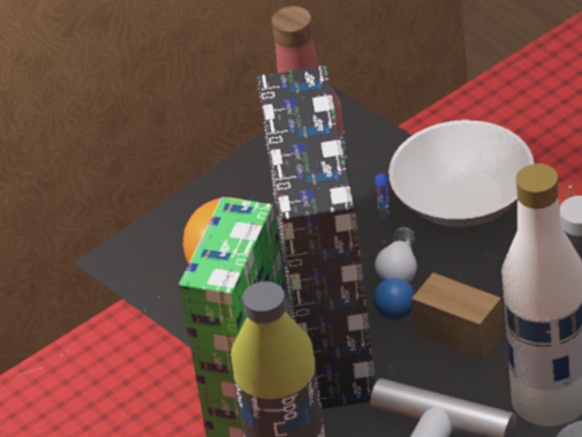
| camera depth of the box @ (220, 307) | 2.26 metres |
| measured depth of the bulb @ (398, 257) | 2.46 metres |
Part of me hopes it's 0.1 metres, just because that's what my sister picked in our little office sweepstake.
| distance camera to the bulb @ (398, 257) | 2.46 metres |
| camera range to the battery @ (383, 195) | 2.55 metres |
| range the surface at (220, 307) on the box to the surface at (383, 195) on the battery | 0.32 metres |
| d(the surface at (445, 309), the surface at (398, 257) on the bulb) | 0.08 metres |
